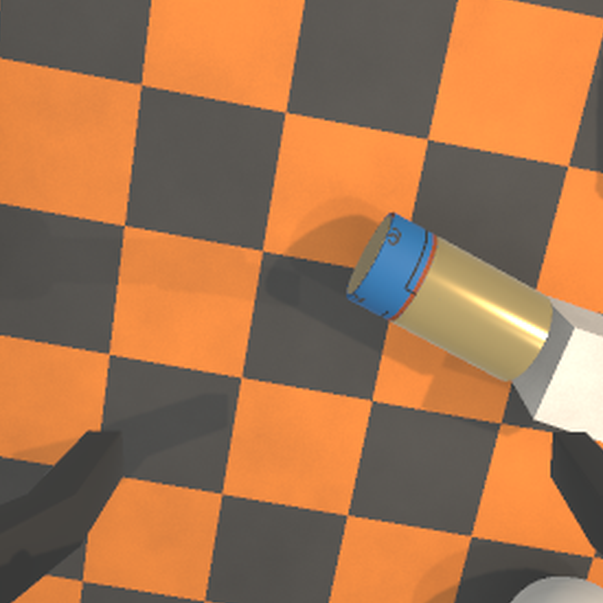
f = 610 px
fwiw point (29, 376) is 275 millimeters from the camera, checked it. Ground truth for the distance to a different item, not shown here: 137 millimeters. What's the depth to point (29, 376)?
275 millimeters.
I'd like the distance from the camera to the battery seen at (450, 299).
212 millimeters.
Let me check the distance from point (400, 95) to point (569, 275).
101 millimeters.
